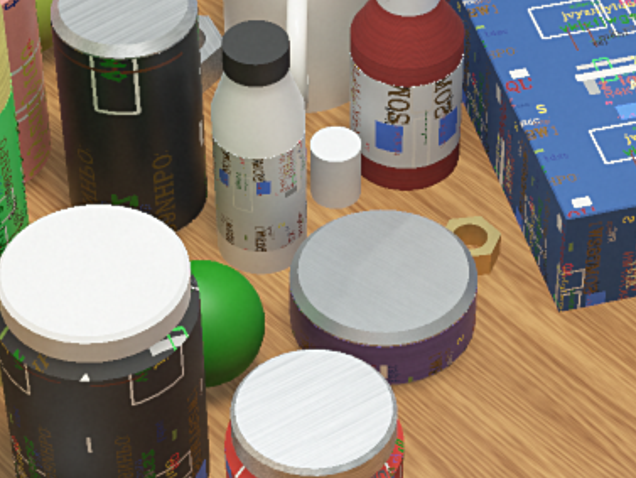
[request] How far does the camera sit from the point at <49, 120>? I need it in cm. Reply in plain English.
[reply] It's 127.1 cm away.
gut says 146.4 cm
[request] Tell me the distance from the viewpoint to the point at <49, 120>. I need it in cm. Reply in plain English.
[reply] Roughly 127.1 cm.
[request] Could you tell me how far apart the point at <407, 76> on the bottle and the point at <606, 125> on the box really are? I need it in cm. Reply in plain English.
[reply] 9.5 cm or so.
